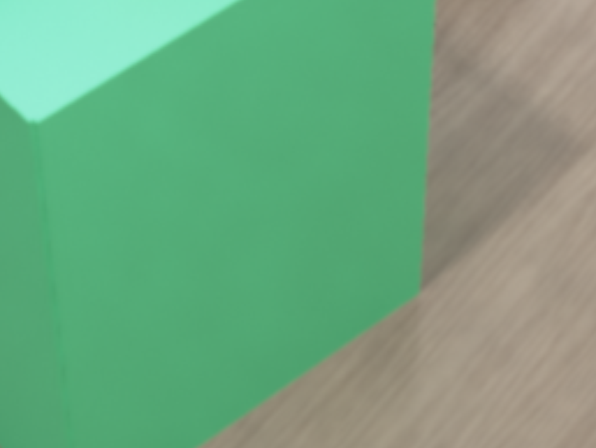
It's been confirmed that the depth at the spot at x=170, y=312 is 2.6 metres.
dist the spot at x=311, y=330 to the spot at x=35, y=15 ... 0.61 metres.
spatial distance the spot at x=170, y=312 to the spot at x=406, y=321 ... 0.39 metres.
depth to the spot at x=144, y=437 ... 2.72 metres.
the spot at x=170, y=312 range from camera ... 2.6 metres.
